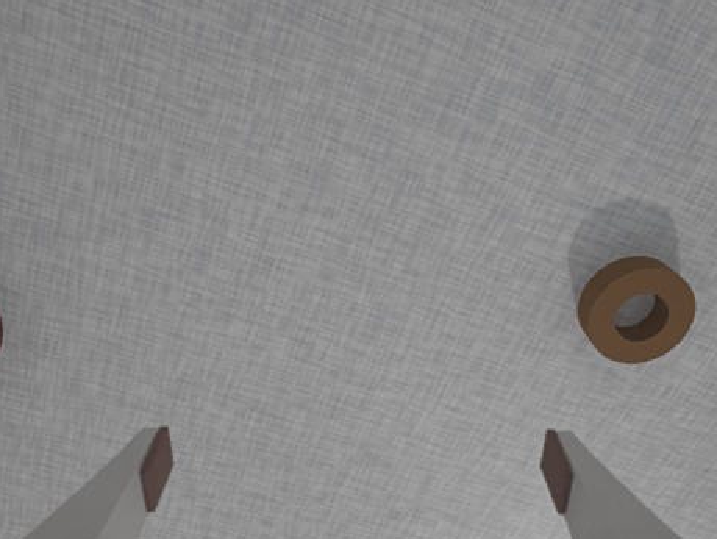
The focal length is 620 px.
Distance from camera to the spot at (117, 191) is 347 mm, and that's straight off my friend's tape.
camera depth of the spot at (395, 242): 362 mm
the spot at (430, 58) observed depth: 323 mm
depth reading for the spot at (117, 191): 347 mm
